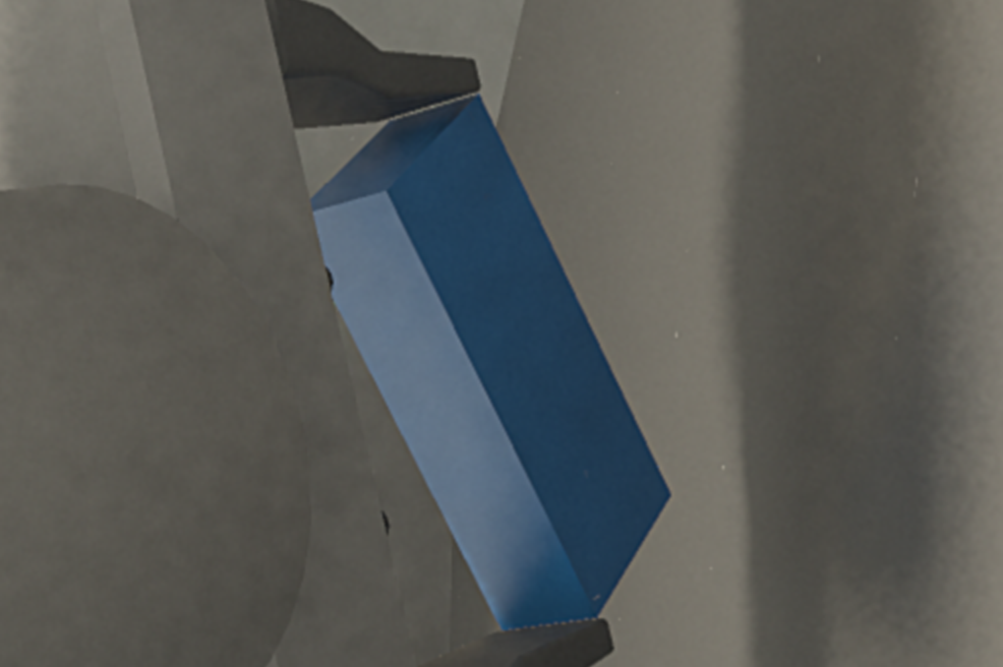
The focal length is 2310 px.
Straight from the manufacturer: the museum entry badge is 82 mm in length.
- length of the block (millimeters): 83
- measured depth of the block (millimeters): 355
